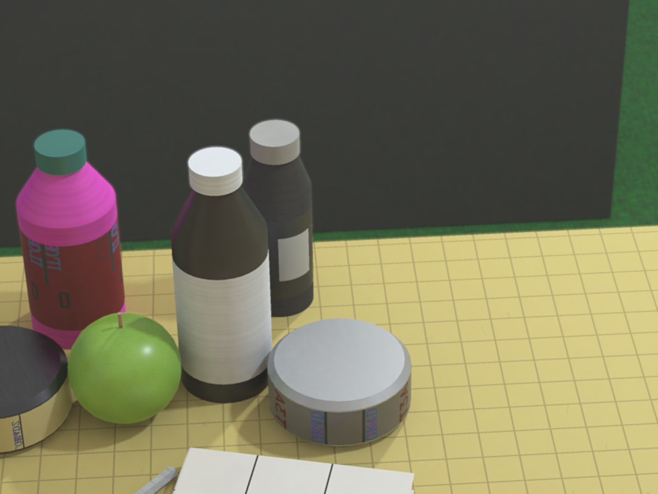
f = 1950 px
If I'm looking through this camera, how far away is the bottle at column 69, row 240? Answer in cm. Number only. 116.5
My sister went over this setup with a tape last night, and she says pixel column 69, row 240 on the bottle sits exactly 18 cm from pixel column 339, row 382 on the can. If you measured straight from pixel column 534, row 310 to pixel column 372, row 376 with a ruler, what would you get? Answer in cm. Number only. 15
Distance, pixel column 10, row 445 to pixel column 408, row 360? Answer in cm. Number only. 23.1
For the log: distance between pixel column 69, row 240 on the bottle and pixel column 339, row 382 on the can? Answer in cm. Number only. 18
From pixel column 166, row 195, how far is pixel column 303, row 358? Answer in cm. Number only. 143.6
